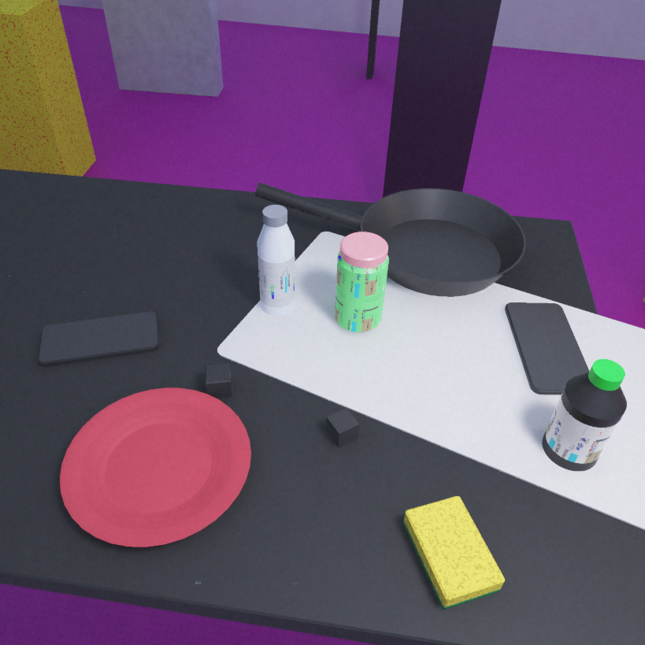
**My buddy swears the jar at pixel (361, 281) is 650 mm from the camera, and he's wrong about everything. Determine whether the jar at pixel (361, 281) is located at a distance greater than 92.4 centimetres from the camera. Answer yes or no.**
No

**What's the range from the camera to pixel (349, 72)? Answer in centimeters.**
Roughly 352.9 centimetres

